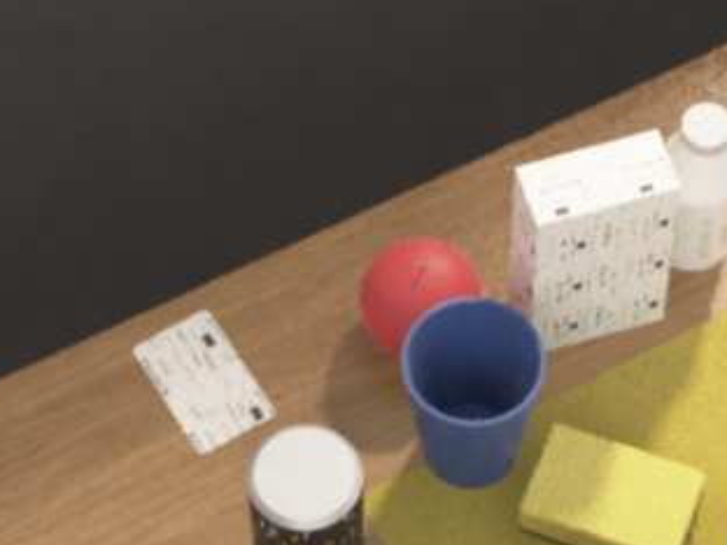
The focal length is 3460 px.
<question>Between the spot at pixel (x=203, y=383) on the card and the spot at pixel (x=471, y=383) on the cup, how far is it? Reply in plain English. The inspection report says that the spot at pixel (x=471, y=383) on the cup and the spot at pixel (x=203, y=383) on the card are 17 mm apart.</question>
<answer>17 mm can't be right. It looks like about 17 centimetres.</answer>
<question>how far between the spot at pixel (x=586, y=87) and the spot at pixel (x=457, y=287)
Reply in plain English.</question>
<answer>77 centimetres</answer>
